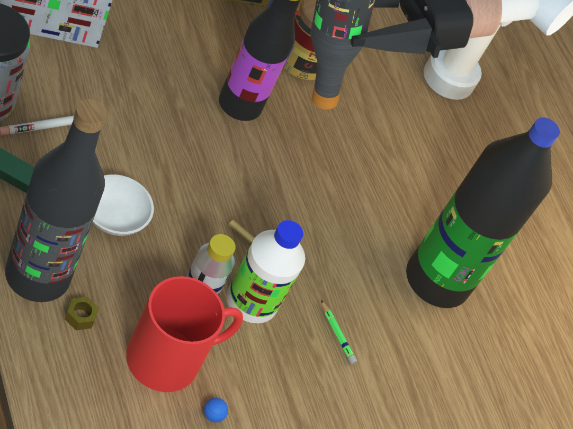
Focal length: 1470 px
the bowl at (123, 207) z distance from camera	1.76 m
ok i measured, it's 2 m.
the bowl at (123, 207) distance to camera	2 m
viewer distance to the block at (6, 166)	1.96 m
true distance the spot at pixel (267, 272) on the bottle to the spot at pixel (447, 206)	0.28 m
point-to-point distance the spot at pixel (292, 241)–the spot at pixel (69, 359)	0.32 m
